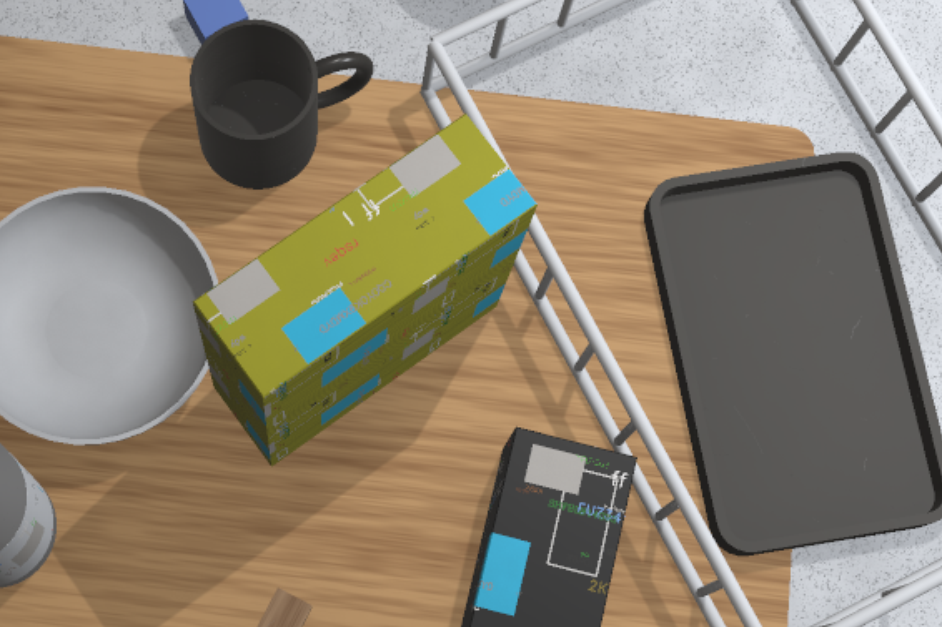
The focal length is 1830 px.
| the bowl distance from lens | 108.9 cm |
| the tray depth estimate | 109 cm |
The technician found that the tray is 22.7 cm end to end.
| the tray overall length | 22.7 cm |
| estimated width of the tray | 14.3 cm |
